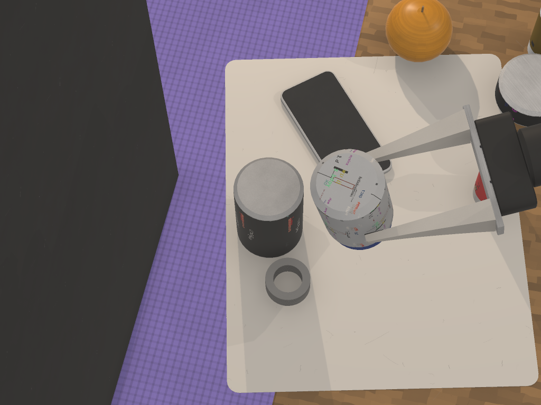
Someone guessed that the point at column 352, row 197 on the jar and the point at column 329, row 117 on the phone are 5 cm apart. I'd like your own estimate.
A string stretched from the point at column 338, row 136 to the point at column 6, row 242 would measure 40 cm.
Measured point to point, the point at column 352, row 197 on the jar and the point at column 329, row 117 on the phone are 40 cm apart.
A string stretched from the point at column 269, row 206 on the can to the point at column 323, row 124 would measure 19 cm.
